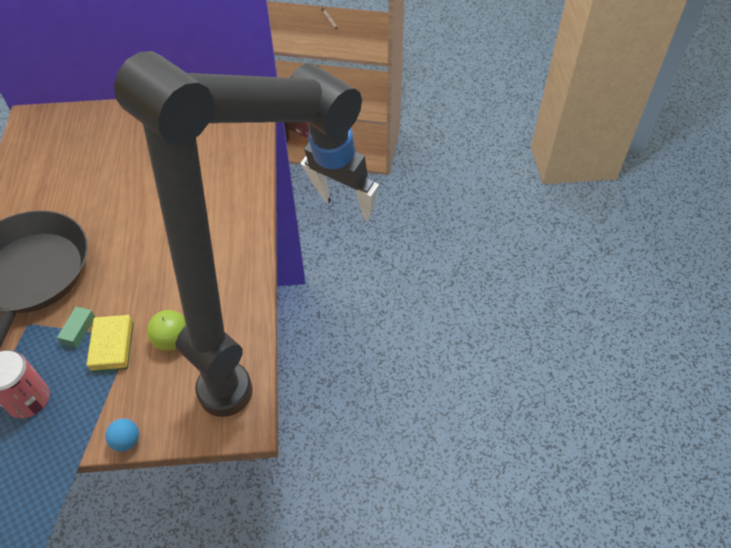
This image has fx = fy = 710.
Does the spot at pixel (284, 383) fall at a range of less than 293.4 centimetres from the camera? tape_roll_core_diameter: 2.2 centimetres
Yes.
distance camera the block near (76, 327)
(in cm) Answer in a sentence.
Its depth is about 128.1 centimetres.
